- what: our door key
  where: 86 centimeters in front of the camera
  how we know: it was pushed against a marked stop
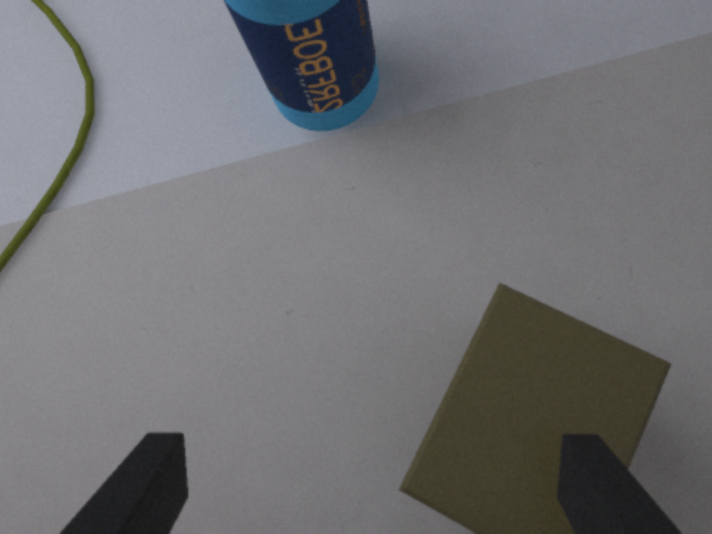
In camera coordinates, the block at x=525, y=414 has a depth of 14 centimeters.
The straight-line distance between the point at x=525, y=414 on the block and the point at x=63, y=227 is 20 centimeters.
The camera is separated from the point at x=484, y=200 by 22 centimeters.
